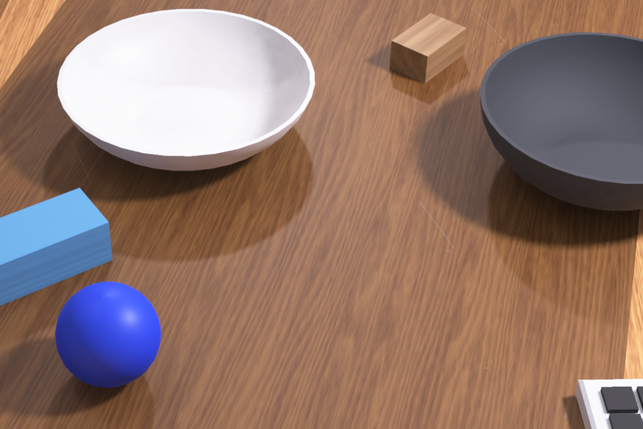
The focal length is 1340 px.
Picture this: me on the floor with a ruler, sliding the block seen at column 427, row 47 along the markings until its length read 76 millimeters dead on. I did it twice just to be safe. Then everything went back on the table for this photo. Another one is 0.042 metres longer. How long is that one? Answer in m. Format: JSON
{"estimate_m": 0.118}
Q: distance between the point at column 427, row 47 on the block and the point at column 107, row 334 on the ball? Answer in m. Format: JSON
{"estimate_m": 0.495}
